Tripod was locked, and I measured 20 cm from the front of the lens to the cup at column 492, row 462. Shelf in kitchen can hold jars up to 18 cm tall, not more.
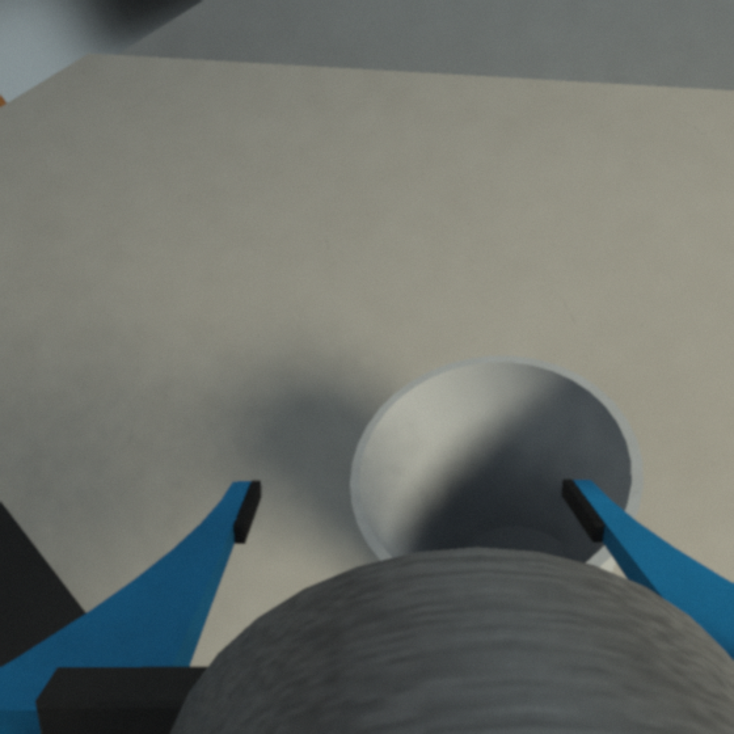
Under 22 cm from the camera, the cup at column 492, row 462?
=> Yes
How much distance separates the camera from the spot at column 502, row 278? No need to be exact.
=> Around 31 cm
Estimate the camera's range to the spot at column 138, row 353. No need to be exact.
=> Around 35 cm
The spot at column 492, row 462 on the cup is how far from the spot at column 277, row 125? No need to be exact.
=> Around 40 cm
